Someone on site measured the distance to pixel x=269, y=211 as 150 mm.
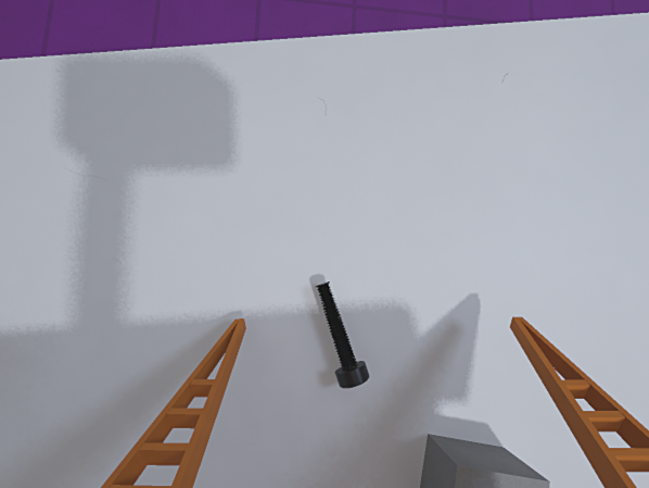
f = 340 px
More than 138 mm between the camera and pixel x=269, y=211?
Yes.
